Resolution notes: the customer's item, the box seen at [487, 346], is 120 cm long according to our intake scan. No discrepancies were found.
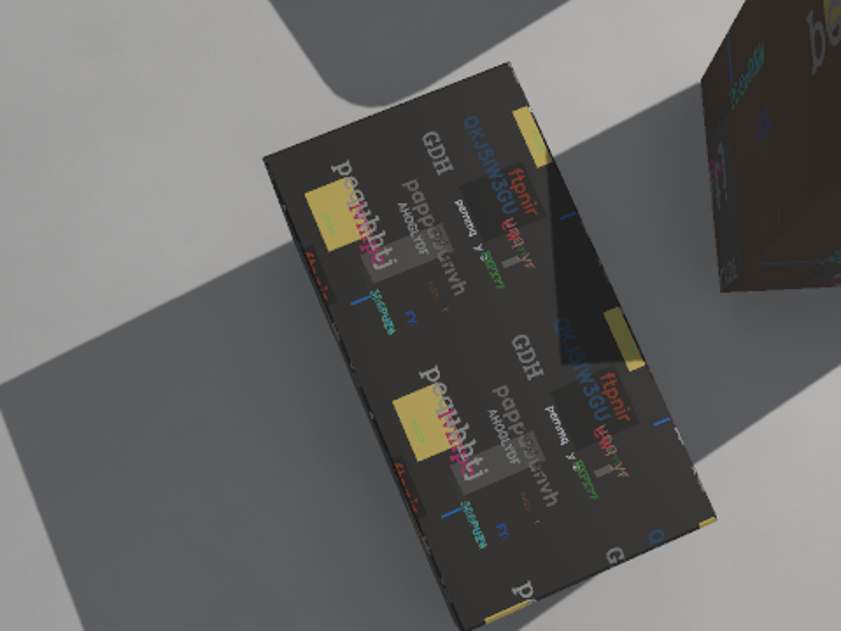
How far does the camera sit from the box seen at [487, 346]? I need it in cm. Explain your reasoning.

120 cm can't be right, so I'll go by the picture.
Actual span ~ 12.2 cm
Edge pixels: (381, 110), (588, 576)
Span in pixels = sqrt((588 - 381)**2 + (576 - 110)**2) = 510 px
Focal length ~ 1290 px
Depth = focal length * actual span / span in pixels = 1290 * 12.2 / 510 = 30.9 cm
